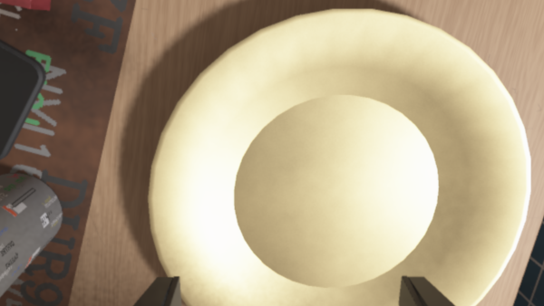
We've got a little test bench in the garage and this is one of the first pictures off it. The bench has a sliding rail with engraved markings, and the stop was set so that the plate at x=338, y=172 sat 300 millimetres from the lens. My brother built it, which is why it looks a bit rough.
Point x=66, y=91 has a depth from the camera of 278 millimetres.
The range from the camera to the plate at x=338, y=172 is 300 millimetres.
